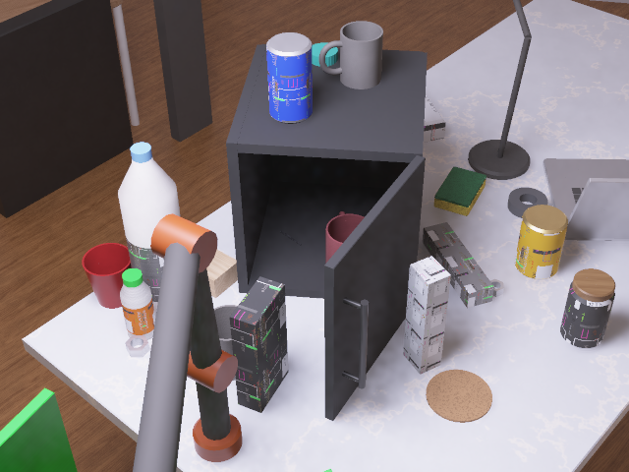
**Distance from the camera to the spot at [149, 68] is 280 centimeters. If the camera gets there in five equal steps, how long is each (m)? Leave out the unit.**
0.56

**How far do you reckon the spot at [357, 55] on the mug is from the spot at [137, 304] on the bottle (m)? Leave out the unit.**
0.42

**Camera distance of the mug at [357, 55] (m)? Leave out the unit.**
1.2

